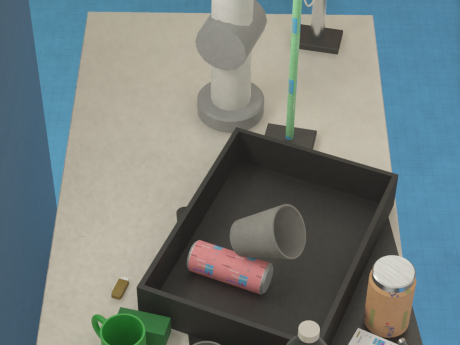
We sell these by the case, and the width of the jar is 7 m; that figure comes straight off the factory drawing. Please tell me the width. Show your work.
7 m can't be right, so I'll go by the picture.
Distance from the camera ~ 183.1 cm
Edge pixels: (367, 293), (413, 299)
Size in pixels = sqrt((413 - 367)**2 + (299 - 293)**2) = 46 px
Focal length ~ 1190 px
Physical size = distance from the camera * size in pixels / focal length = 183.1 * 46 / 1190 = 7.1 cm
